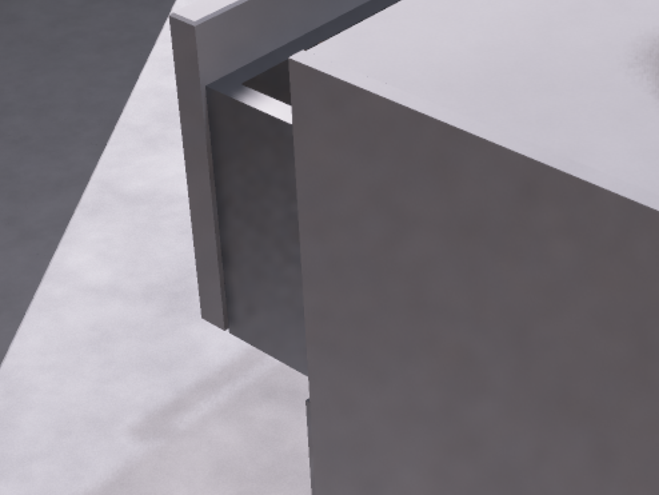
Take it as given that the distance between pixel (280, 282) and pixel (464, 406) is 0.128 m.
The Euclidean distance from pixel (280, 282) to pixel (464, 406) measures 0.128 m.
